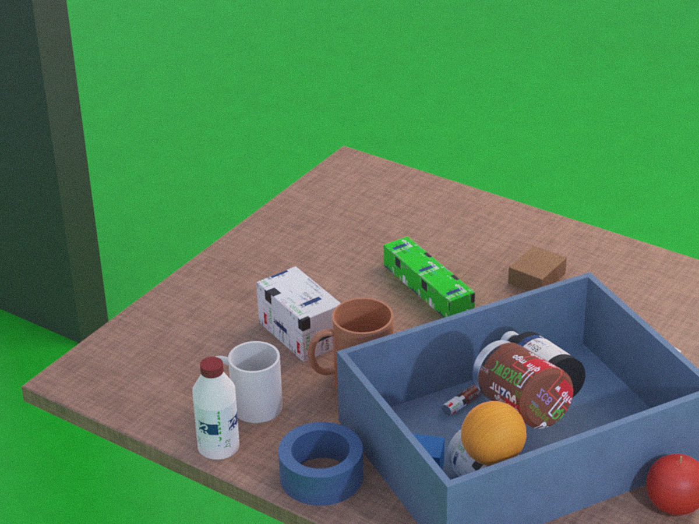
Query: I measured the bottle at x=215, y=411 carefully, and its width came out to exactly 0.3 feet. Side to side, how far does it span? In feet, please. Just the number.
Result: 0.3
